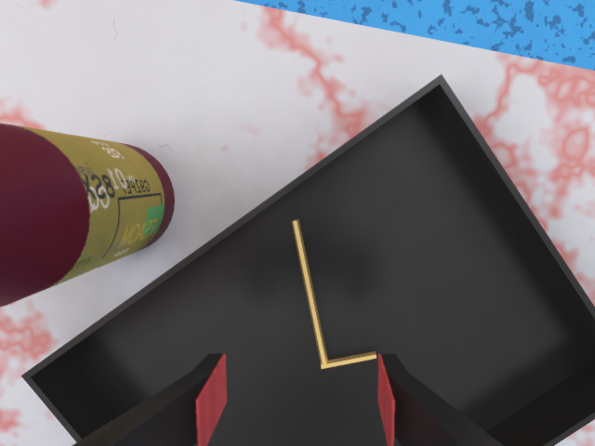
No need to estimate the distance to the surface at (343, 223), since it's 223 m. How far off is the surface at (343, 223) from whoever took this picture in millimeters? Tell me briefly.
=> 223 m can't be right. It looks like about 223 millimetres.
